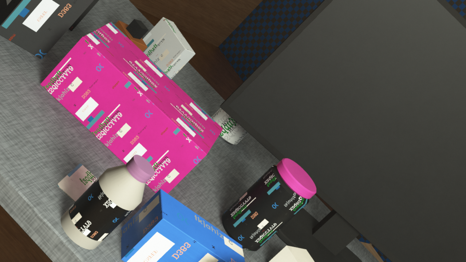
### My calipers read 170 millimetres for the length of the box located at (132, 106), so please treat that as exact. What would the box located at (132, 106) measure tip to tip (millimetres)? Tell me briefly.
From what you told me, 170 millimetres.

